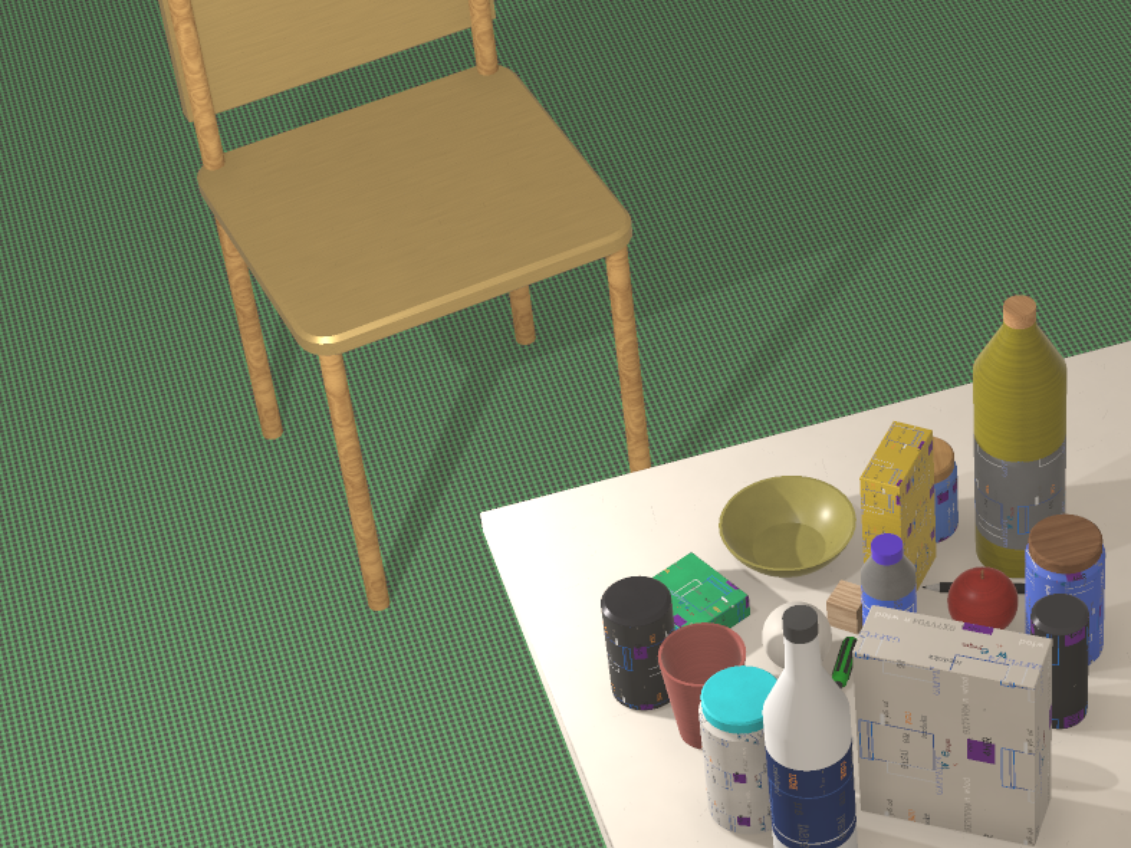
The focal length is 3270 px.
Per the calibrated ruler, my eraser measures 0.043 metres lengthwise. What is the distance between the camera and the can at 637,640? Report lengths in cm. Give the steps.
True span ≈ 13.2 cm
Edges: (633, 576), (648, 709)
Apparent span = √((648 − 633)² + (709 − 576)²) = 134 px
Depth = focal length × true span / apparent span = 3270 × 13.2 / 134 = 322.1 cm
